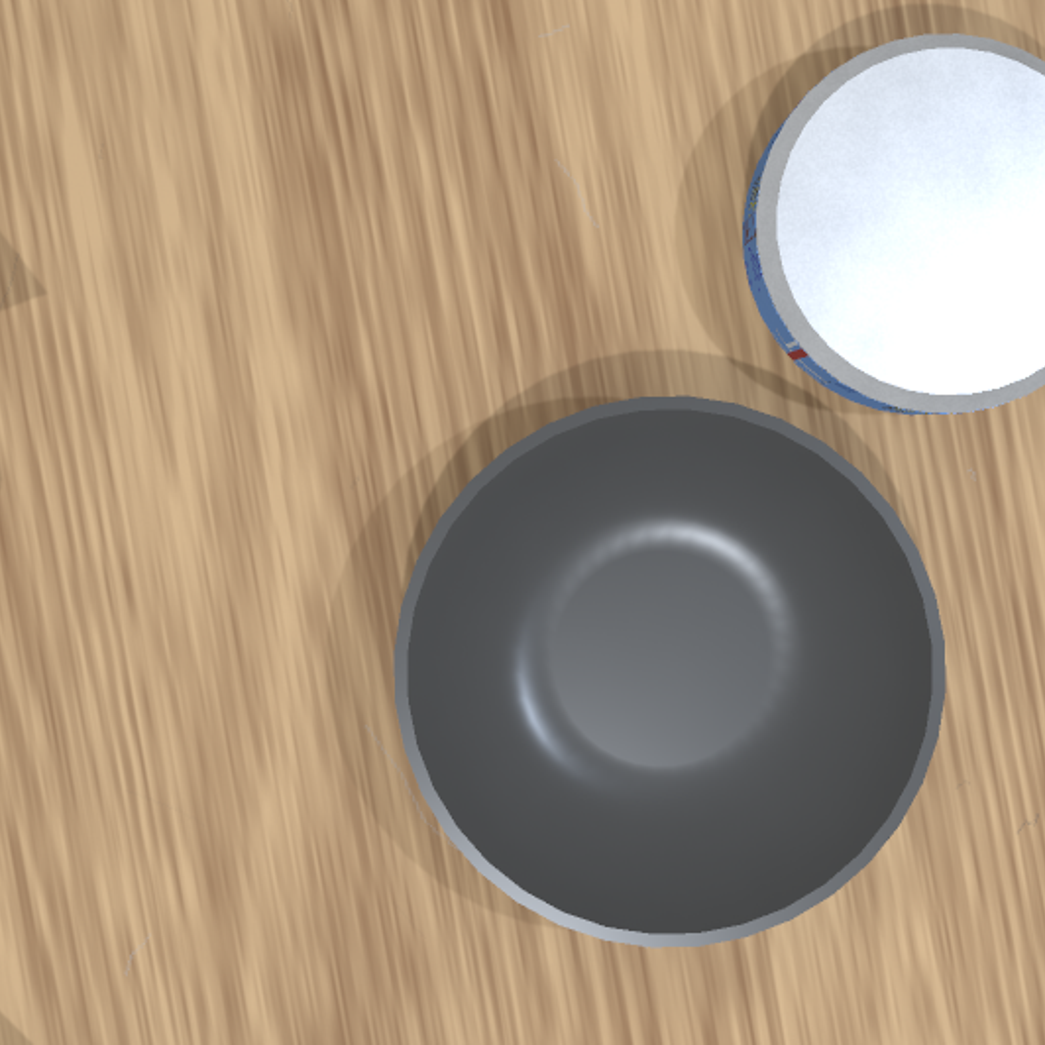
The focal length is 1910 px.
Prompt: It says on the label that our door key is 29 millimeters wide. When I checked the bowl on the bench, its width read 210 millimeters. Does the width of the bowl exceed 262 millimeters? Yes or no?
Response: no

